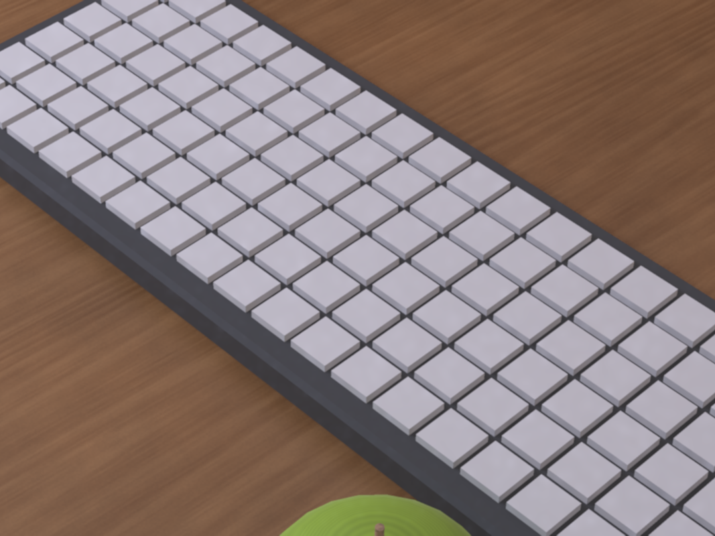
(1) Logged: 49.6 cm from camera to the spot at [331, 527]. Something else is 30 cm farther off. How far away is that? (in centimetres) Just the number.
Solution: 79.6
